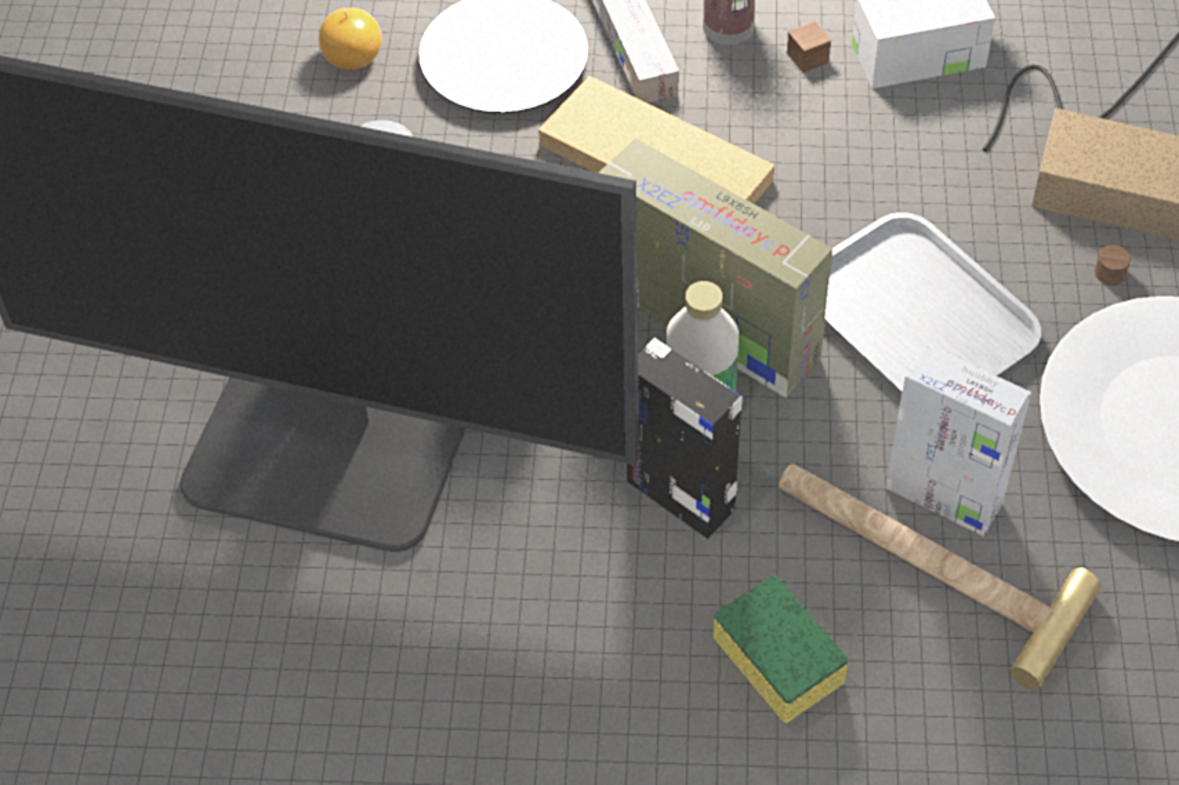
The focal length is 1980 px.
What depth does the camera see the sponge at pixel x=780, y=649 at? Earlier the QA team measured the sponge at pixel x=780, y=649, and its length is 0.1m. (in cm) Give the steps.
True size ~ 10.0 cm (from the question)
Endpoints: (738, 597), (821, 697)
Size in pixels = sqrt((821 - 738)**2 + (697 - 597)**2) = 130 px
Distance from the camera = focal length * true size / size in pixels = 1980 * 10.0 / 130 = 152.3 cm
